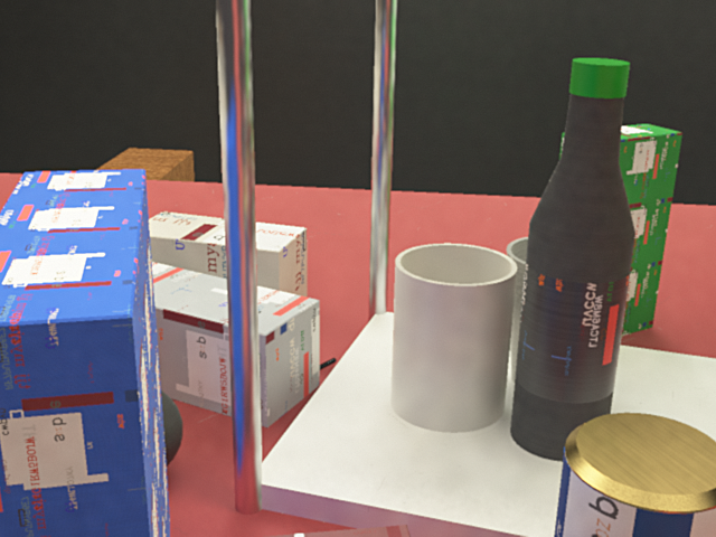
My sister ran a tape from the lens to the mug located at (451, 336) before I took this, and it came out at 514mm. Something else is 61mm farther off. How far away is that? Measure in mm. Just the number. 575
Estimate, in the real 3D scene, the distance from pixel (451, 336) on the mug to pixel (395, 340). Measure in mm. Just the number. 46
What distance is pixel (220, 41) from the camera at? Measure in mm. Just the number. 397
